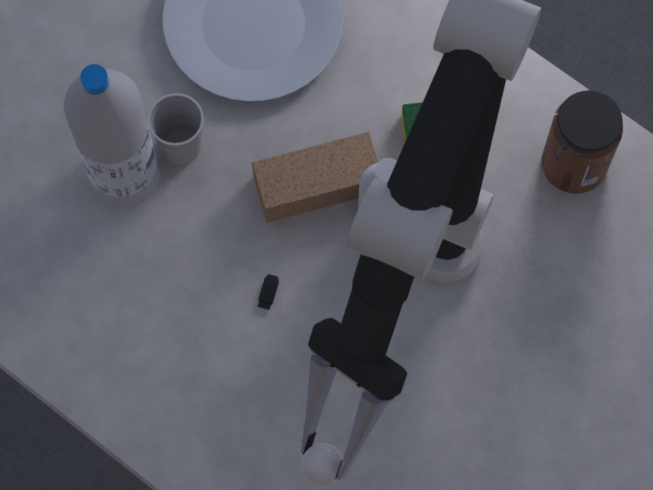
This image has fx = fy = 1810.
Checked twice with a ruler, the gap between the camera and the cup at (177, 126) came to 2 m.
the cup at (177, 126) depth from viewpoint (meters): 2
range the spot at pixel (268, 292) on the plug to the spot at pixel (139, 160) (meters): 0.2
